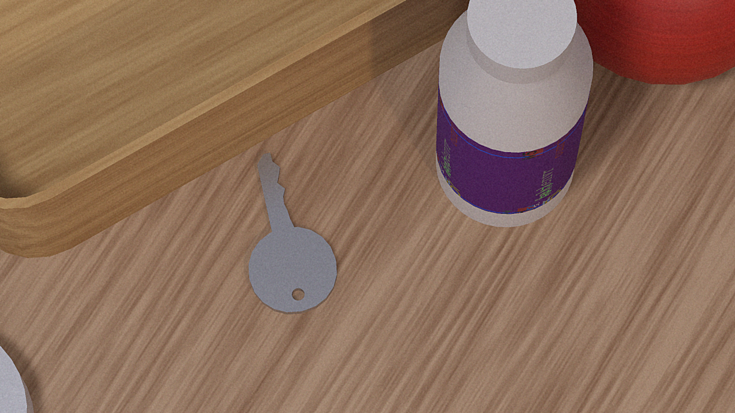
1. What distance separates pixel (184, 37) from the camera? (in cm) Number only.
91
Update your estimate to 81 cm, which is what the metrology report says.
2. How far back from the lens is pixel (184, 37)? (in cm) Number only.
81
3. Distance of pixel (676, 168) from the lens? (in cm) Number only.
80
